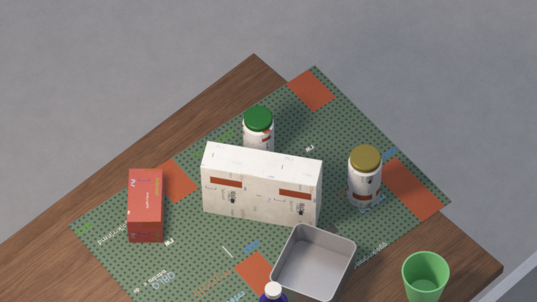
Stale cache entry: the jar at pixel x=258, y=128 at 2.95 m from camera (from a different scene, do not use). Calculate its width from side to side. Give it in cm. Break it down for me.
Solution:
Distance from the camera: about 392.0 cm
Opposite edges: (242, 128), (273, 128)
Span in the image = 273 - 242 = 31 px
Focal length: about 2020 px
Real span = distance from the camera * span in the image / focal length = 392.0 * 31 / 2020 = 6.0 cm
